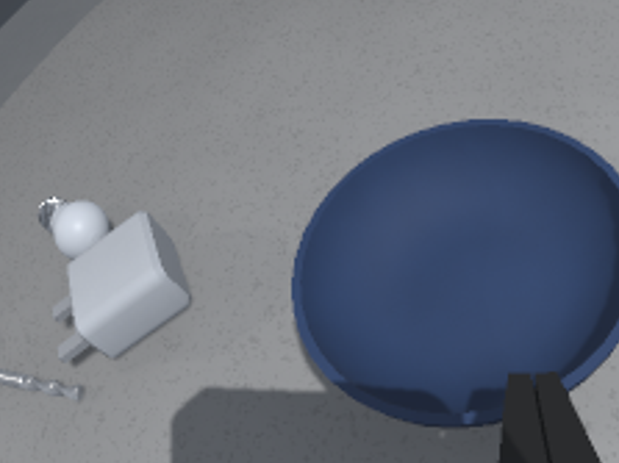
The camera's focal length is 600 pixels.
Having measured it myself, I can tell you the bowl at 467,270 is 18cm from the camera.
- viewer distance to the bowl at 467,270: 18cm
